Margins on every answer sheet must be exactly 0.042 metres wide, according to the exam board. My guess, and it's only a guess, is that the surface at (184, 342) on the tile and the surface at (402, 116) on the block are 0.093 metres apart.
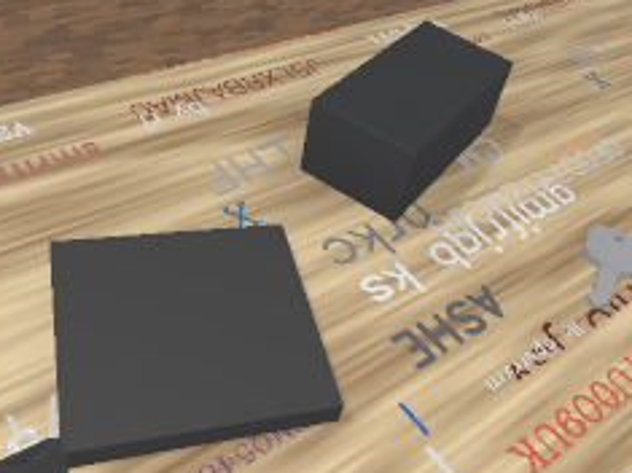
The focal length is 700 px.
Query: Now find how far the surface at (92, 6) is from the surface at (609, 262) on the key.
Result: roughly 2.116 metres
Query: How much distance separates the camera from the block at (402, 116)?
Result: It's roughly 0.249 metres from the lens.
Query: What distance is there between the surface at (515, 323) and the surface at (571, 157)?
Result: About 0.11 metres apart.
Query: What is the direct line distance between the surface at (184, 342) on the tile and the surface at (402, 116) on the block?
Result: 0.112 metres or so.
